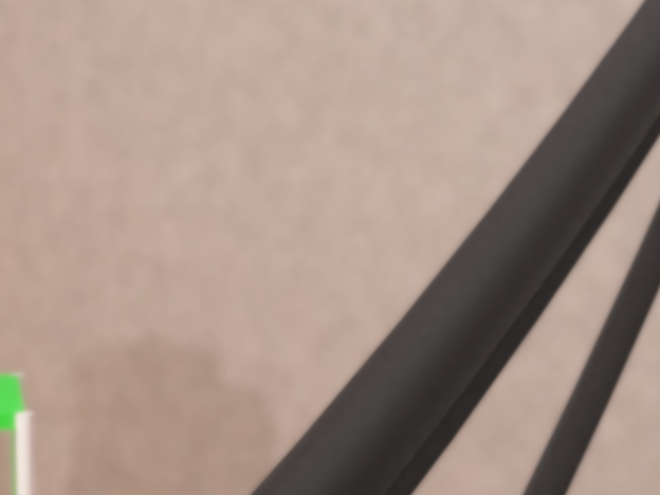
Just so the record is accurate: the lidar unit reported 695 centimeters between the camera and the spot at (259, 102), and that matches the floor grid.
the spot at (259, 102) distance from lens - 695 centimeters
